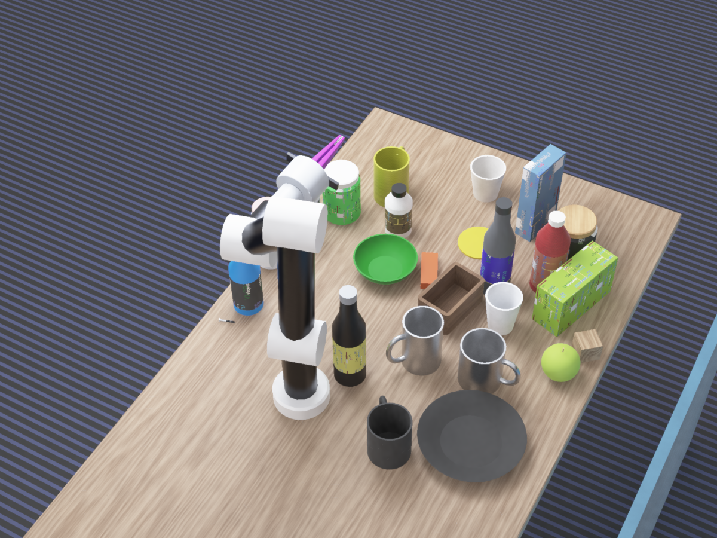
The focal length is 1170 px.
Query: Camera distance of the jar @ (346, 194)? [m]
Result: 2.33
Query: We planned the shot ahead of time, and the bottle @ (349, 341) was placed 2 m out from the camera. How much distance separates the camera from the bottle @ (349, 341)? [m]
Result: 2
